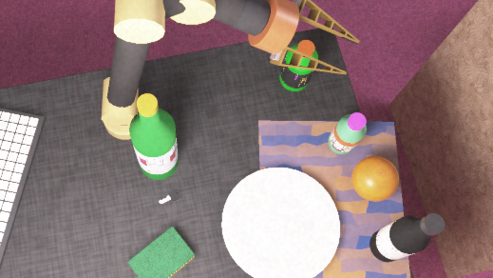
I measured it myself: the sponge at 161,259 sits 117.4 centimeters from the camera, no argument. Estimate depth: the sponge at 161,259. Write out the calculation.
Depth = 117.4 cm (from the question)
Answer: 117.4 cm
